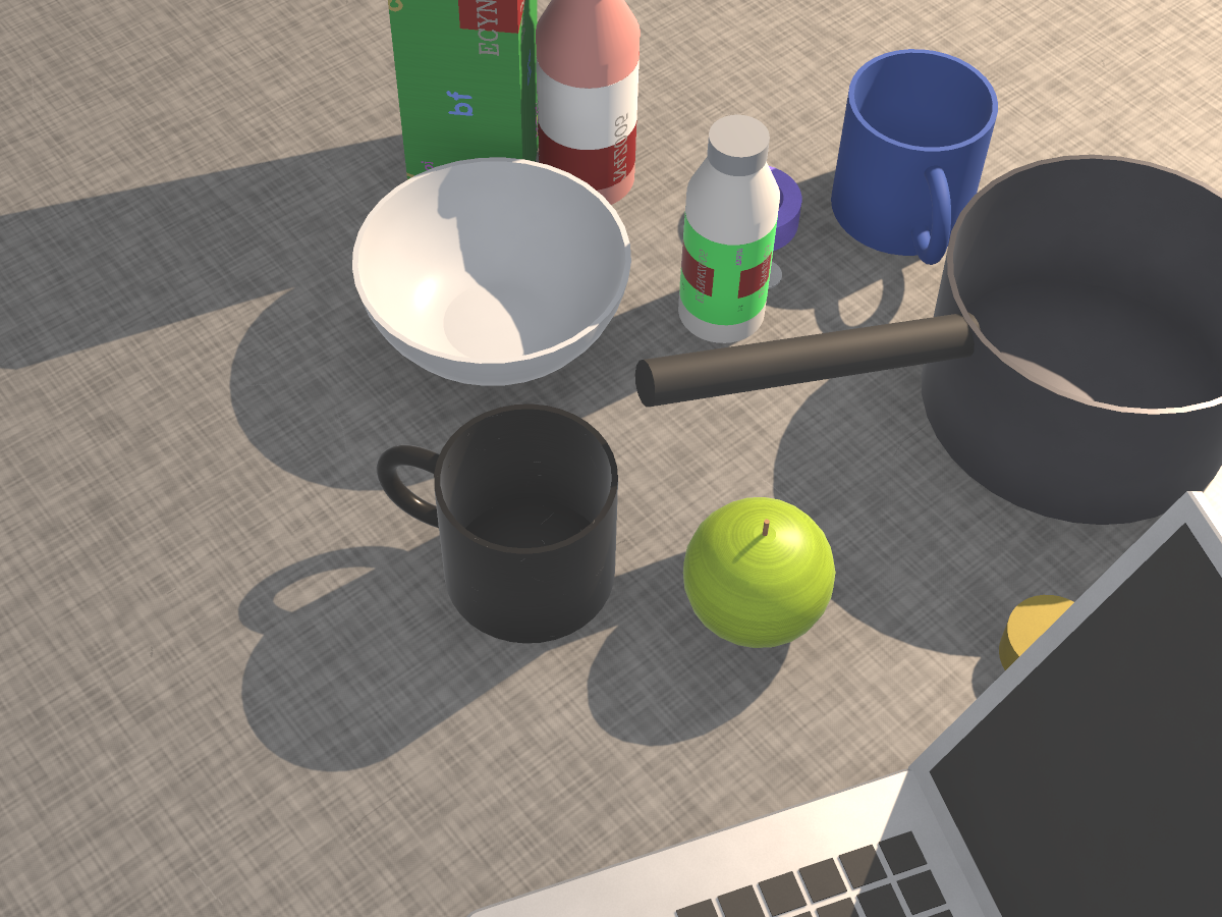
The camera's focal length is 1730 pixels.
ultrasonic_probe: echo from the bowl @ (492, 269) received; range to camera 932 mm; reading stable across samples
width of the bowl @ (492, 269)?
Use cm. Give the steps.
Depth ≈ 93.2 cm (given)
Edge pixels: (353, 272), (628, 272)
Size in the image = 628 - 353 = 275 px
Actual size = depth · size in the image / focal length = 93.2 · 275 / 1730 = 14.8 cm
